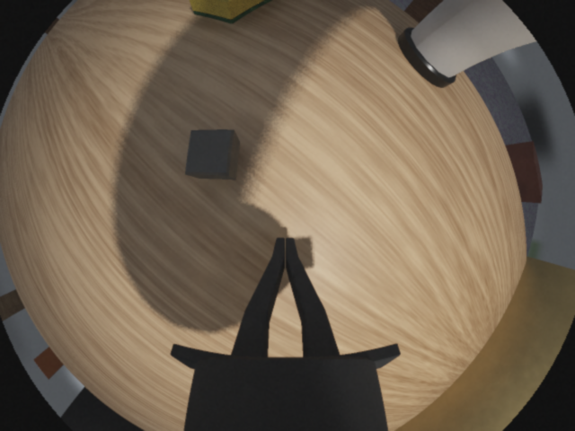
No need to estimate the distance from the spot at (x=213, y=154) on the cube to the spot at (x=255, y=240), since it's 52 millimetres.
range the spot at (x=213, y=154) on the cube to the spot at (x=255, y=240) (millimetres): 52
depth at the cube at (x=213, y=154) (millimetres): 78
